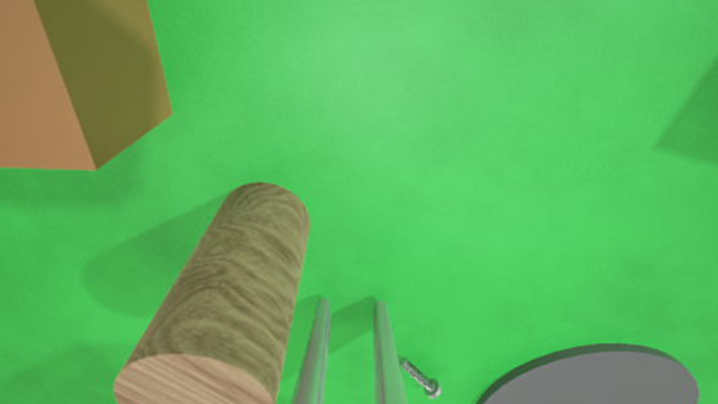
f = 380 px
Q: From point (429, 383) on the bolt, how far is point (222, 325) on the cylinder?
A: Around 11.7 centimeters.
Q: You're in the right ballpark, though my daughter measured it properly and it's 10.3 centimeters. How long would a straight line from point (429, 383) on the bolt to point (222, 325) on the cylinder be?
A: Straight line: 10.3 centimeters.
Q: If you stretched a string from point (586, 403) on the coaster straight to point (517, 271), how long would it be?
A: 7.5 centimeters
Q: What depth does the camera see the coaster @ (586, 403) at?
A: 14.4 centimeters from the camera.
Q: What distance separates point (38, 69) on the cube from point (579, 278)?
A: 13.8 centimeters
